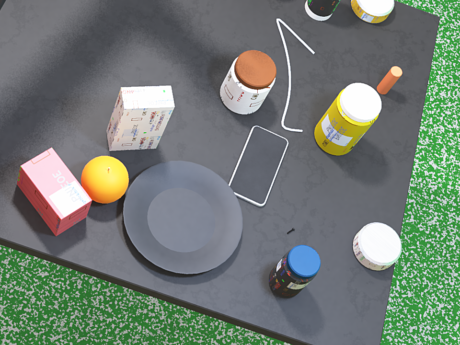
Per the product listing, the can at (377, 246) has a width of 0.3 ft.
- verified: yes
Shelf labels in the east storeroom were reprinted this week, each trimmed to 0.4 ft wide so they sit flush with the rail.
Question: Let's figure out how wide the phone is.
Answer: about 0.3 ft

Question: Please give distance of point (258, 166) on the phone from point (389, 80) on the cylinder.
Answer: about 1.2 ft

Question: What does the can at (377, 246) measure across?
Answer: 0.3 ft

